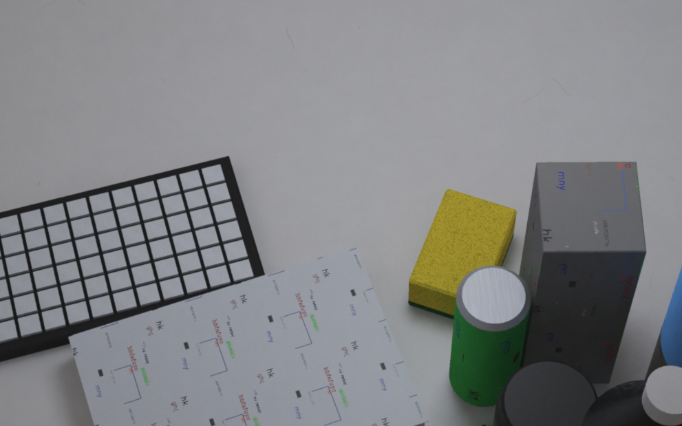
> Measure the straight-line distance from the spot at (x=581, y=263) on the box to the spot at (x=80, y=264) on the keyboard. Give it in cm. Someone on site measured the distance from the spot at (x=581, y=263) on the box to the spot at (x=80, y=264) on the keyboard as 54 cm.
54 cm
